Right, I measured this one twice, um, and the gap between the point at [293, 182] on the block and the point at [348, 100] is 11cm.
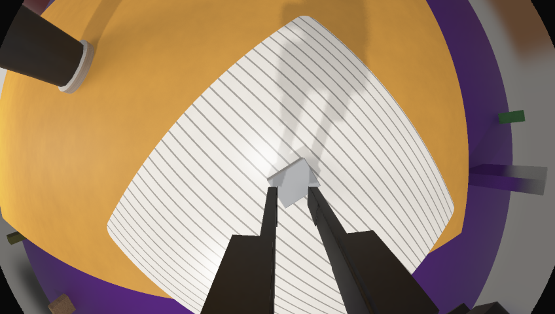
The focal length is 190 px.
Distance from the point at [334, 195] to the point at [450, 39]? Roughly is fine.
Straight line: 260cm.
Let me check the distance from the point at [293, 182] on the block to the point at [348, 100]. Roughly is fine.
You said it's 11cm.
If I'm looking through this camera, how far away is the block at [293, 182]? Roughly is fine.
That's 17cm.
